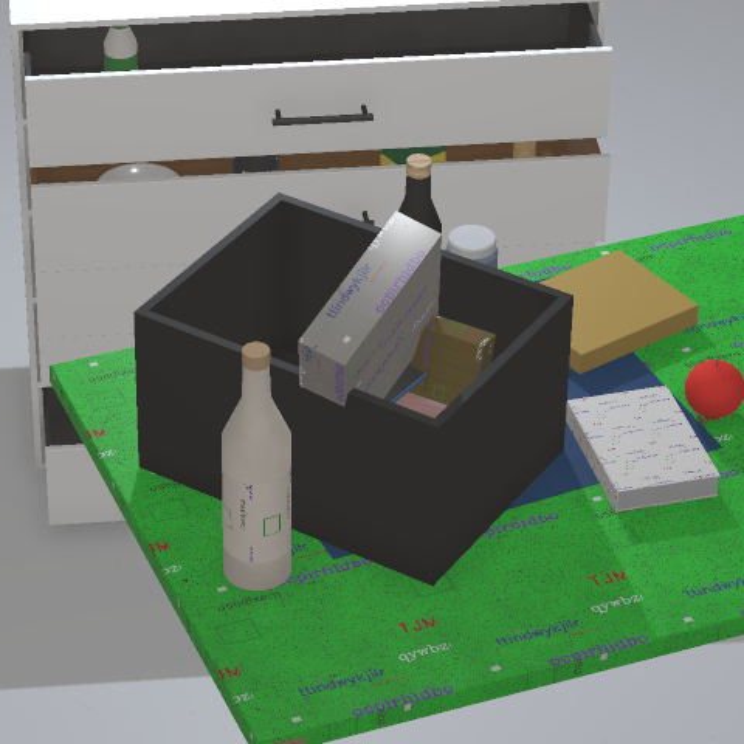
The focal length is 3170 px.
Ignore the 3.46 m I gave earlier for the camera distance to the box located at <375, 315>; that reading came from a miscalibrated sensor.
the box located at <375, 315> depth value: 3.42 m
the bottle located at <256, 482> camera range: 3.43 m
